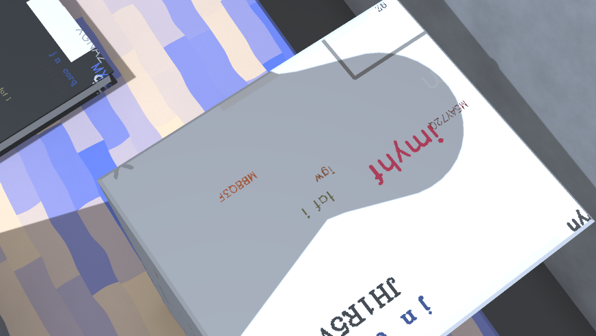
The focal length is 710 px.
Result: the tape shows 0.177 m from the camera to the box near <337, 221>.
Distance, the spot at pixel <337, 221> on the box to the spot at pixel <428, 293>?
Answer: roughly 0.028 m
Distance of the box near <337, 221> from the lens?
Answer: 0.177 m
